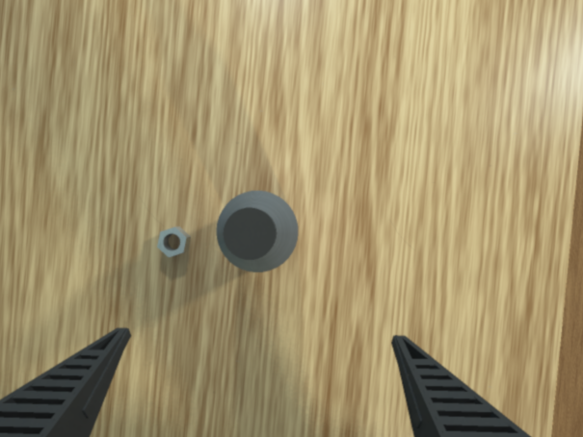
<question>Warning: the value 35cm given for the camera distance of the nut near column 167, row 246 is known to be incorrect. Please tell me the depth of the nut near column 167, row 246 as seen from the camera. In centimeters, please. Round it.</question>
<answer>Looks like 31cm.</answer>
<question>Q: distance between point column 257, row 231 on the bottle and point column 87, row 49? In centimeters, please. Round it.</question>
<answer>About 29cm.</answer>
